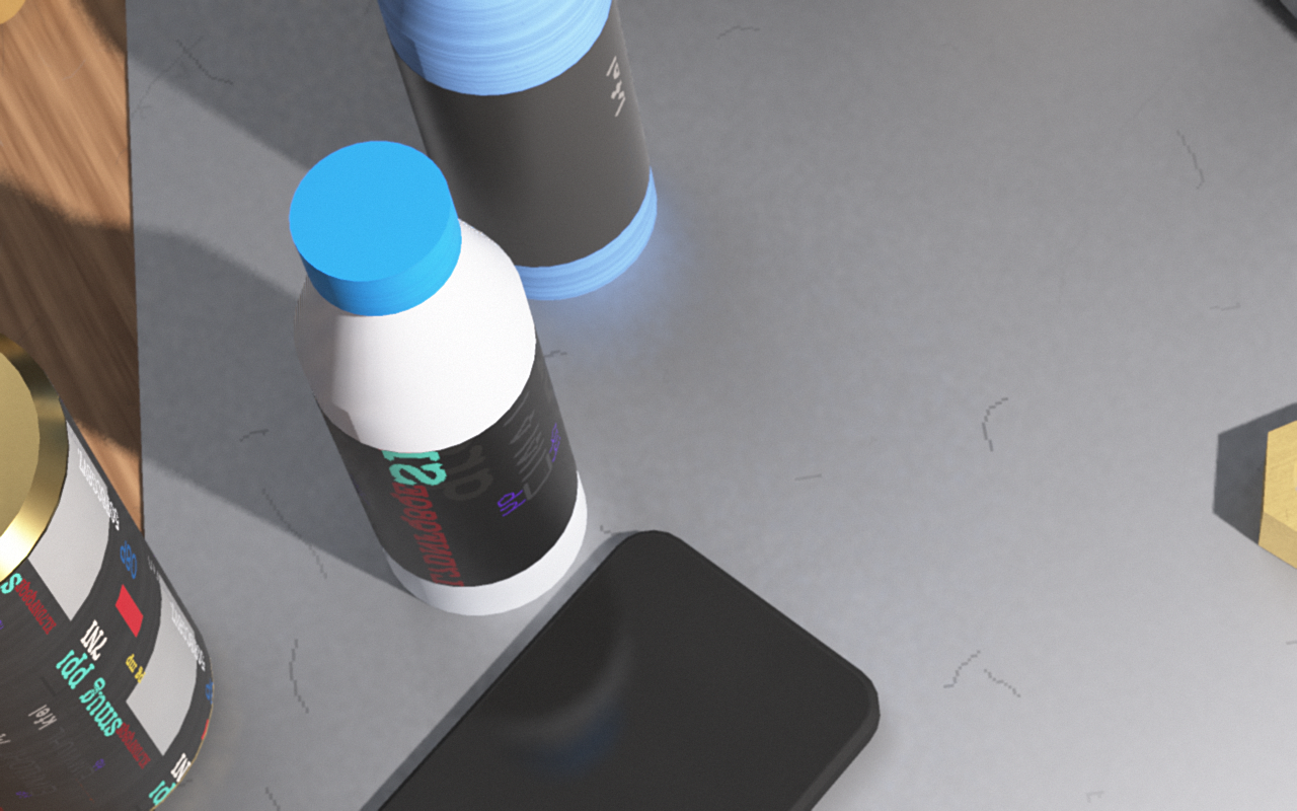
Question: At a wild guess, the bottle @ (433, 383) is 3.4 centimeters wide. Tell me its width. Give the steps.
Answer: Distance from the camera ≈ 60.7 cm
Edge pixels: (323, 413), (538, 341)
Size in pixels = √((538 - 323)² + (413 - 341)²) = 227 px
Focal length ≈ 3110 px
Actual size = distance from the camera · size in pixels / focal length = 60.7 · 227 / 3110 = 4.4 cm
